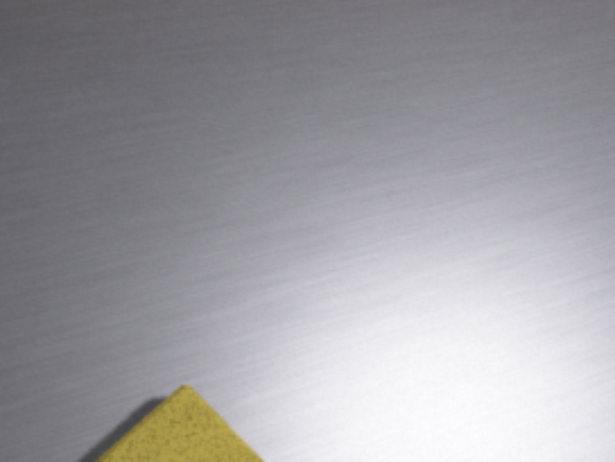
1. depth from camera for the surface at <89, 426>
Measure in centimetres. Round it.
27
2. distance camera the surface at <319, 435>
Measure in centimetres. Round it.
29
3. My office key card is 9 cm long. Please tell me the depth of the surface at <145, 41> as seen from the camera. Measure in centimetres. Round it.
35
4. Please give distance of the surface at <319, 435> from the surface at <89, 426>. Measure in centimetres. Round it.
9
